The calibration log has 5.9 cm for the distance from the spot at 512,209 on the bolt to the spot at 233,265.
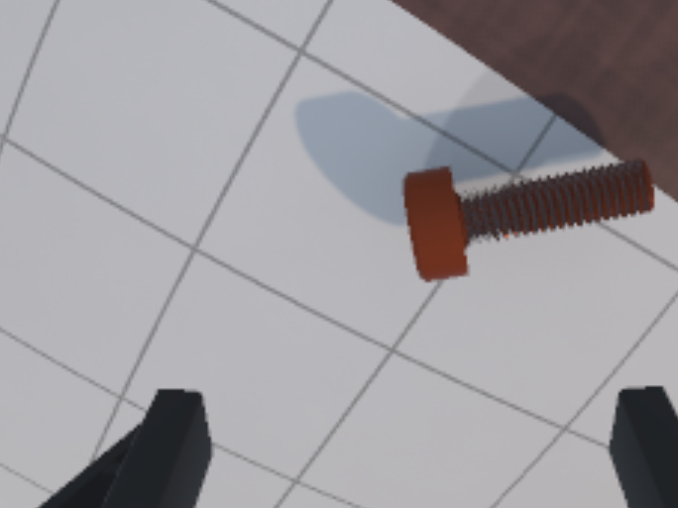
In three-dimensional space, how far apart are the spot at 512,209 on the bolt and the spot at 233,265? 5.9 cm
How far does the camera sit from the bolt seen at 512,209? 12.7 cm
